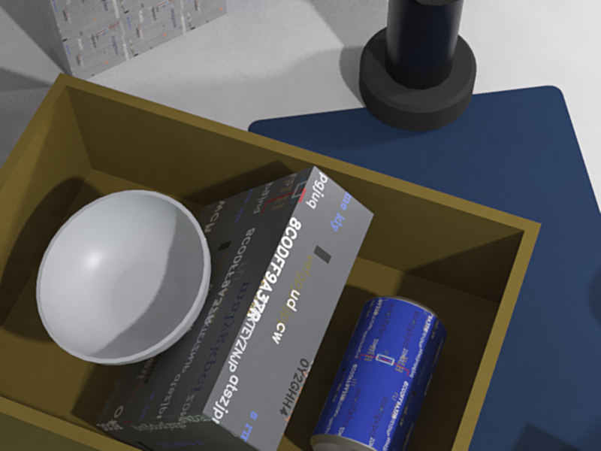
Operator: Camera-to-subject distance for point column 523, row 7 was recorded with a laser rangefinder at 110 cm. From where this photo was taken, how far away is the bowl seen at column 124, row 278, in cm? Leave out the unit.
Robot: 86.4
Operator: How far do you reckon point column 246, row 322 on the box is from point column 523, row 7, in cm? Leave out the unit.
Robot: 50.6
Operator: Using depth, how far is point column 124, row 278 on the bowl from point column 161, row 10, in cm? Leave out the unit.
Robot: 29.9
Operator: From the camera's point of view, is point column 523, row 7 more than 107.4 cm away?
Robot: Yes.
